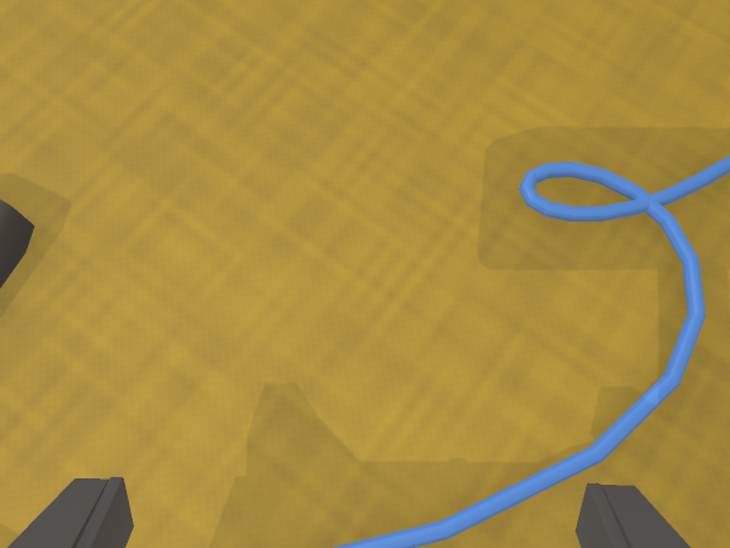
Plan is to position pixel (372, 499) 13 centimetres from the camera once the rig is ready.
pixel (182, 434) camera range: 13 centimetres
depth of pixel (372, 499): 12.7 centimetres
